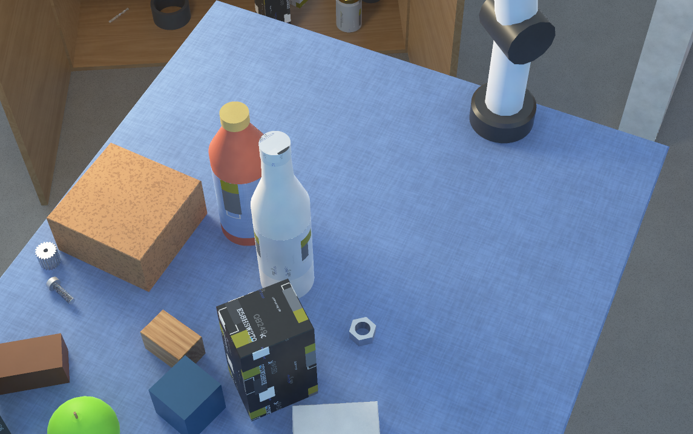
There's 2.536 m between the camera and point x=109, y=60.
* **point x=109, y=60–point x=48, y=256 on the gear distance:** 1.44 m
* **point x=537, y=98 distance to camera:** 2.469 m
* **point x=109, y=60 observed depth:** 2.536 m
